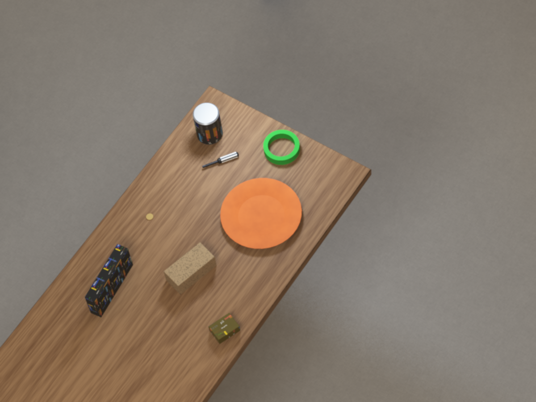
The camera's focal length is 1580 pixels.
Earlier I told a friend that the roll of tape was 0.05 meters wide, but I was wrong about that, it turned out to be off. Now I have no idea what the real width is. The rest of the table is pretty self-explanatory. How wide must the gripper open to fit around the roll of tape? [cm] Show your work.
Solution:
Distance ≈ 440.8 cm
Edges: (263, 149), (299, 144)
Apparent size = √((299 - 263)² + (149 - 144)²) = 36 px
True size = distance × apparent size / focal length = 440.8 × 36 / 1580 = 10.0 cm
